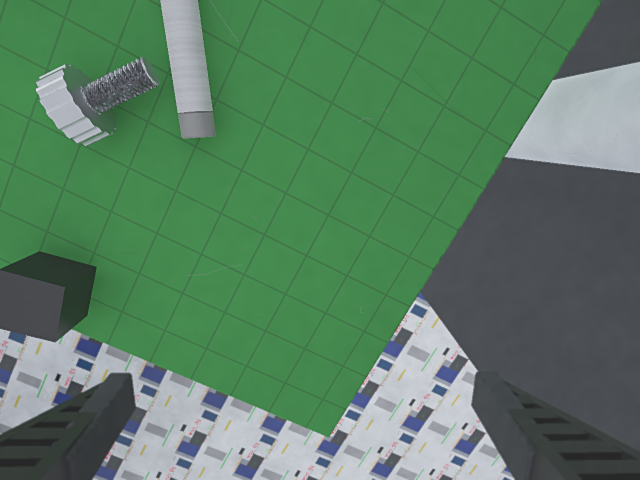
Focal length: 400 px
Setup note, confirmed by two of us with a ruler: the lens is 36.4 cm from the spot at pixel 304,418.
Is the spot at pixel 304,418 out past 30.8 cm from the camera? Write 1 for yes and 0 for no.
1

